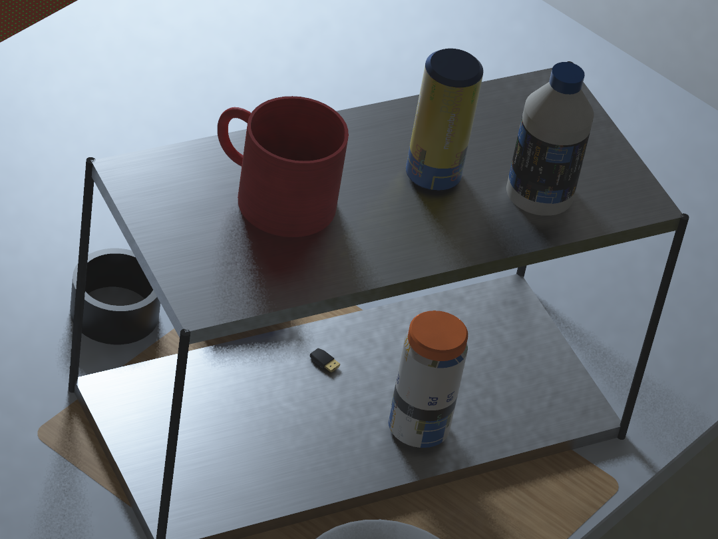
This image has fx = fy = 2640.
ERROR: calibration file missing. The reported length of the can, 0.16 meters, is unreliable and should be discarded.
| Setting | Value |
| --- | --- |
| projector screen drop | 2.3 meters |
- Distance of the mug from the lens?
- Its depth is about 2.32 meters.
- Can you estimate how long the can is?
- I'd say 0.14 meters.
